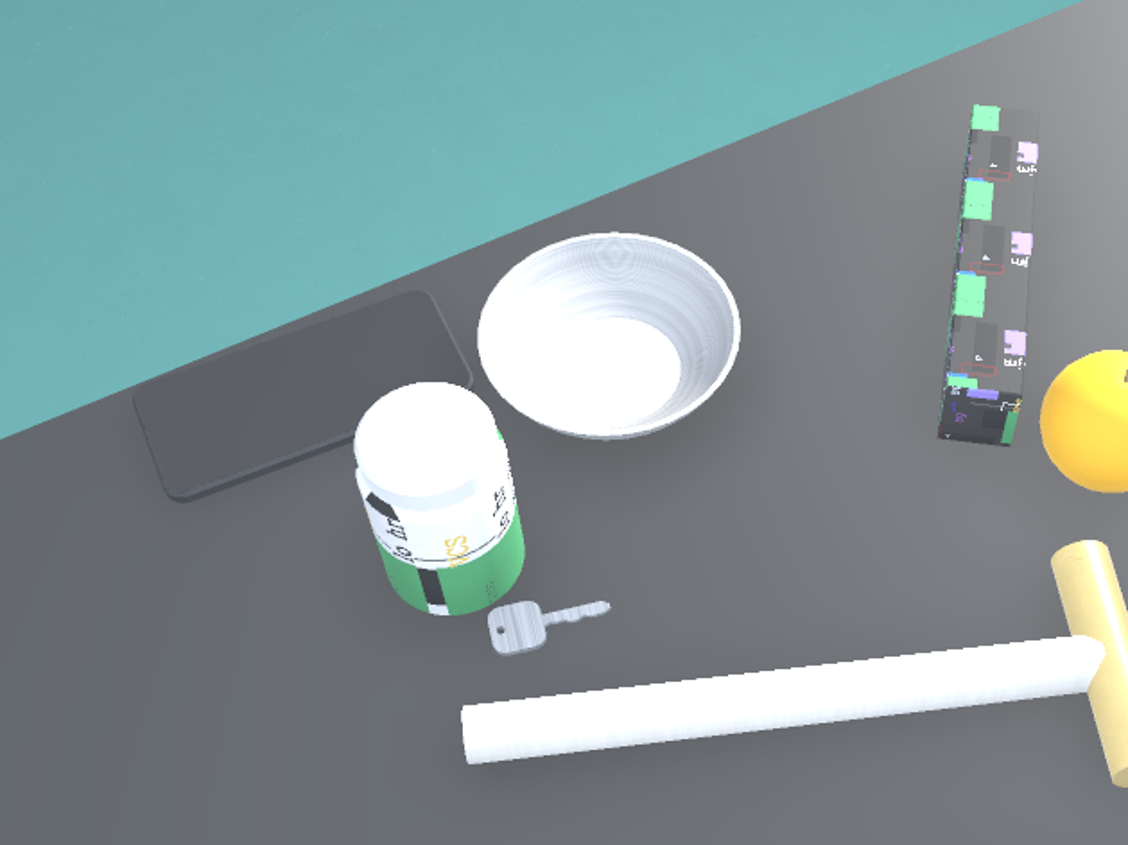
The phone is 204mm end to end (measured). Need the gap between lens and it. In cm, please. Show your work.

Actual span = 20.4 cm (your figure)
Opposite edges: (148, 449), (454, 340)
Apparent span = sqrt((454 - 148)^2 + (449 - 340)^2) = 325 px
Focal length ≈ 1640 px
Distance = focal length * actual span / apparent span = 1640 * 20.4 / 325 = 102.9 cm
